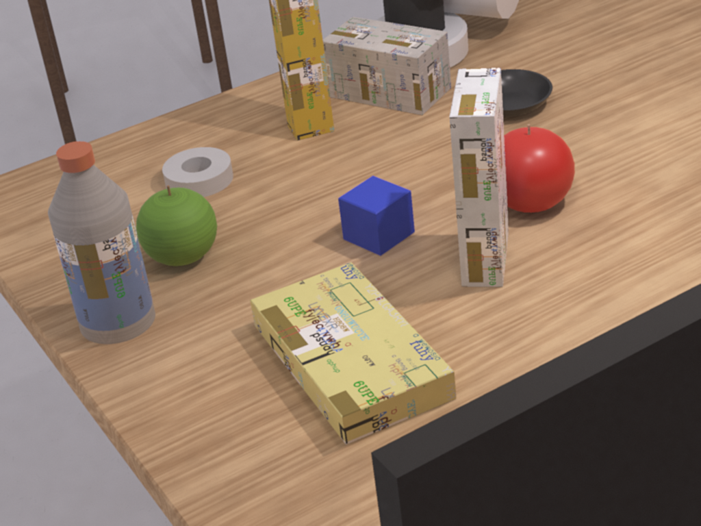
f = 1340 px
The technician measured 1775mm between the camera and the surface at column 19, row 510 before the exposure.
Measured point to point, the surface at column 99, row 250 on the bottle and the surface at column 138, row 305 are 59mm apart.
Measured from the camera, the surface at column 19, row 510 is 1775mm away.
